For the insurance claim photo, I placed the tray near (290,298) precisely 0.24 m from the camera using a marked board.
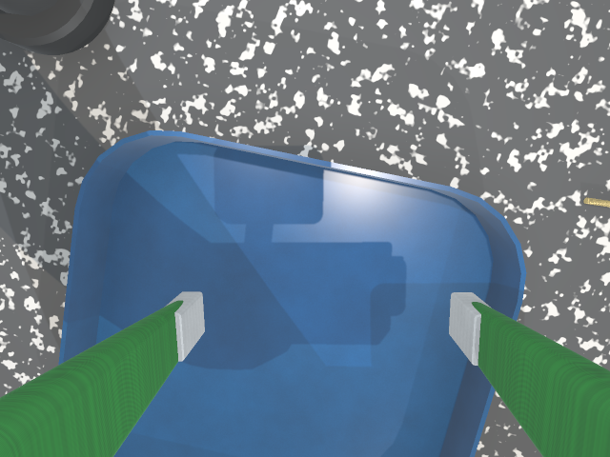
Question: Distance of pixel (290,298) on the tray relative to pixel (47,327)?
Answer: 0.179 m.

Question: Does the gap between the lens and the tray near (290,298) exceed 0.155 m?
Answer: Yes.

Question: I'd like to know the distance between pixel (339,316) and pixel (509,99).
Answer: 0.174 m.

